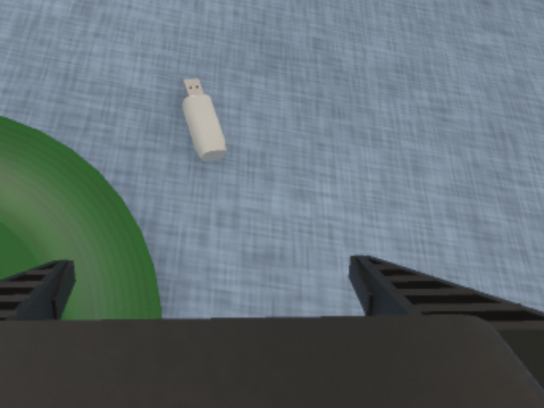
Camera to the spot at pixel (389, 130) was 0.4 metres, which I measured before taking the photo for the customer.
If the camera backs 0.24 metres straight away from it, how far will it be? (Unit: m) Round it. 0.64 metres.
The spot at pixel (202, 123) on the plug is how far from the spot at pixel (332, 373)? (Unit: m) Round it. About 0.24 metres.
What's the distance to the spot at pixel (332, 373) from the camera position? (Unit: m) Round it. About 0.12 metres.
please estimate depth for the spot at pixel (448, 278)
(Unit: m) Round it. About 0.35 metres.
